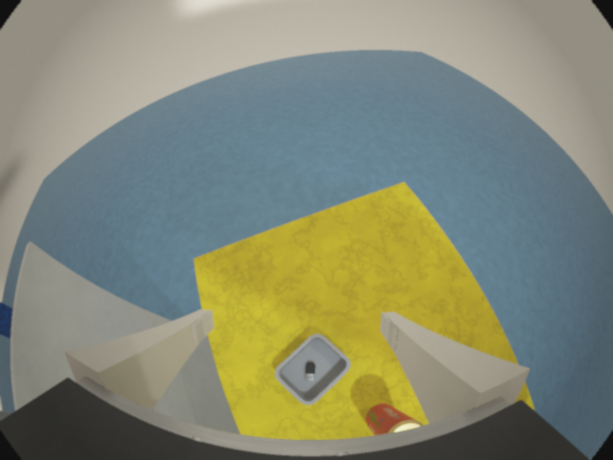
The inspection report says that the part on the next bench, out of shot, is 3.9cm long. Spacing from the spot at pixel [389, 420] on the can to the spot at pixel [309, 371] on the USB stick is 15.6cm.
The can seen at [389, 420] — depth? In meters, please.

0.2 m.

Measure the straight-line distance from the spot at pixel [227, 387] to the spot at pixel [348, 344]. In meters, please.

0.228 m.

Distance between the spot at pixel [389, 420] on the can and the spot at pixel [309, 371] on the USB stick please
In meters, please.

0.156 m.

